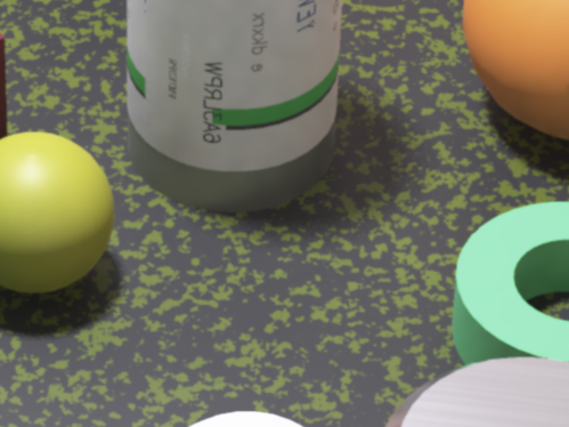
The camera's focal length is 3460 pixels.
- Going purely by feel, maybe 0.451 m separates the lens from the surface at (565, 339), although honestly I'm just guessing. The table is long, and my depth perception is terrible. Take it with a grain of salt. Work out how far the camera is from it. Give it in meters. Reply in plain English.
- The scene depth at the surface at (565, 339) is 0.897 m.
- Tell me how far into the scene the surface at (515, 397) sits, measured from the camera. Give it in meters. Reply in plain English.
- The distance between the lens and the surface at (515, 397) is 0.734 m.
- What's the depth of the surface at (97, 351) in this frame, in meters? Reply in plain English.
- Seen from the camera, the surface at (97, 351) lies at a depth of 0.915 m.
